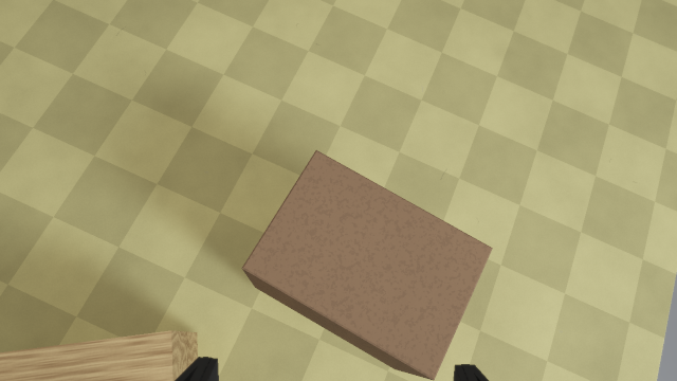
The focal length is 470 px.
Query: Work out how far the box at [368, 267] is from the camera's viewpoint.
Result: 22 cm.
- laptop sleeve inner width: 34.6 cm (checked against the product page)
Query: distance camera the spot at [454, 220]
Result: 32.2 cm.
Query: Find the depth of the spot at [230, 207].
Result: 30.9 cm.
